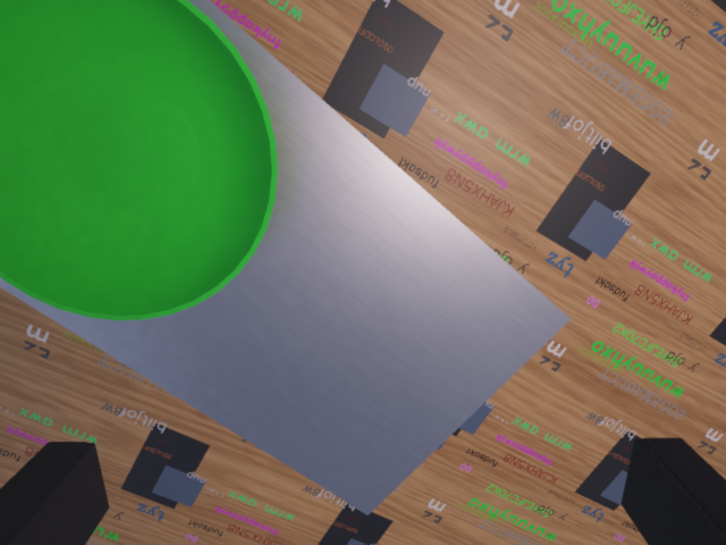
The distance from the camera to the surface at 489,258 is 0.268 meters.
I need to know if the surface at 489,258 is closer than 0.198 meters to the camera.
No.
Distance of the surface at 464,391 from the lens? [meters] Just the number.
0.296
